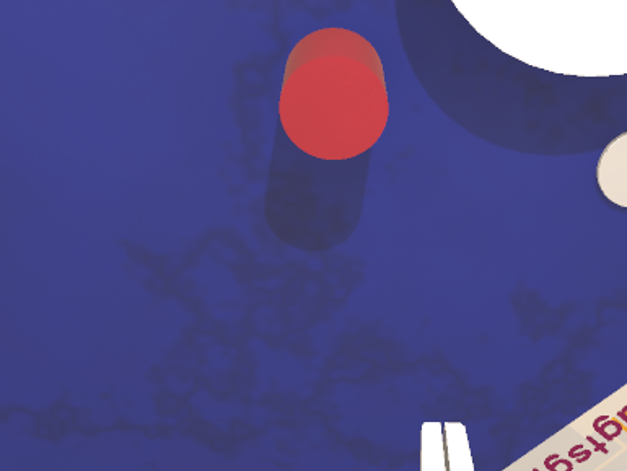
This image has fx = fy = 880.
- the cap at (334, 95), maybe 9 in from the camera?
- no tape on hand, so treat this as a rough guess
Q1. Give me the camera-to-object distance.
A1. 8.8 in

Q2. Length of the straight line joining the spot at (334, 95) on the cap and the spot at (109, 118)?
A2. 2.8 in

